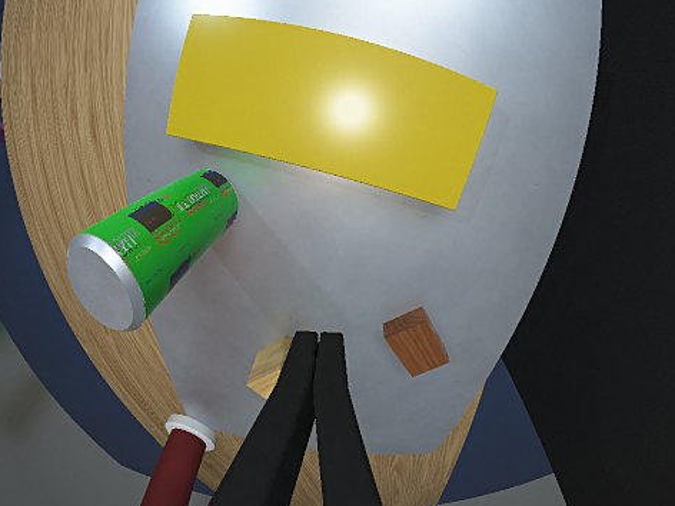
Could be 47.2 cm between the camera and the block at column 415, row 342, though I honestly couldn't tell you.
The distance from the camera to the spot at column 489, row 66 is 16.6 cm.
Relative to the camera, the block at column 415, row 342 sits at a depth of 25.3 cm.
